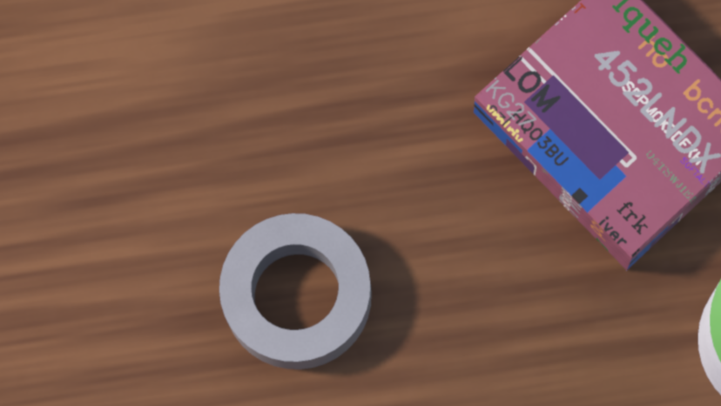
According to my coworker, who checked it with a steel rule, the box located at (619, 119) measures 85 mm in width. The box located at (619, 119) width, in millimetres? 85 mm
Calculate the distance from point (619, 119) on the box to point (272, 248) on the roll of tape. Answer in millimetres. approx. 136 mm
